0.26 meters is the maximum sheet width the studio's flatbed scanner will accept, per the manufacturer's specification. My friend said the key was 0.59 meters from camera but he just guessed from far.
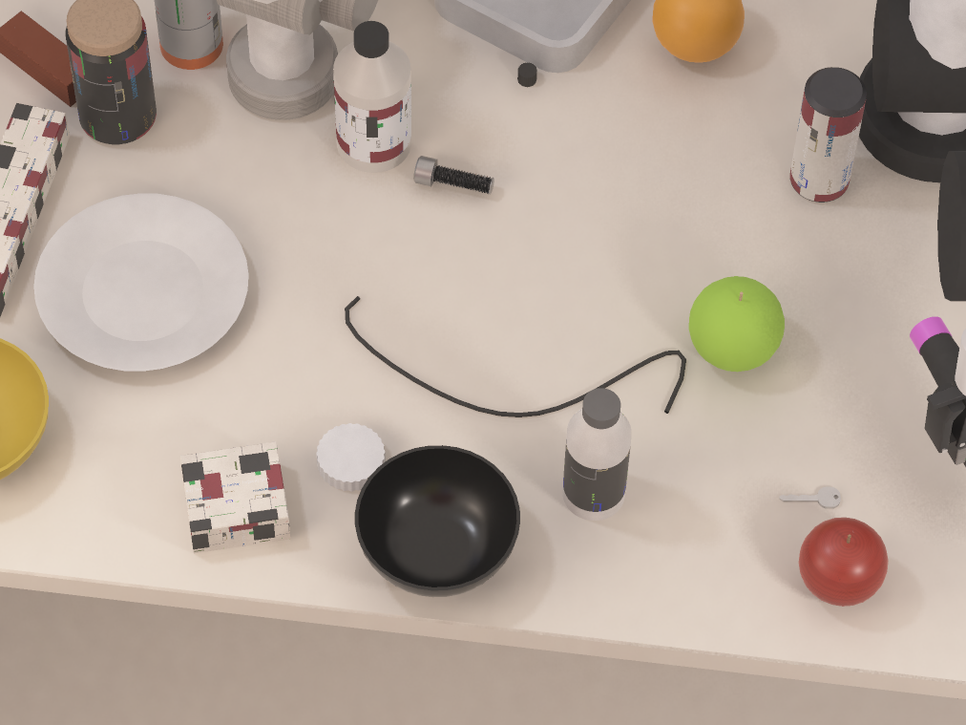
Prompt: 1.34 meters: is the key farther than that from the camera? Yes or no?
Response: Yes.

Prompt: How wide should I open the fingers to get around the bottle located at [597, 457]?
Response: 0.05 meters.

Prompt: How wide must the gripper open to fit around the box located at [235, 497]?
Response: 0.08 meters.

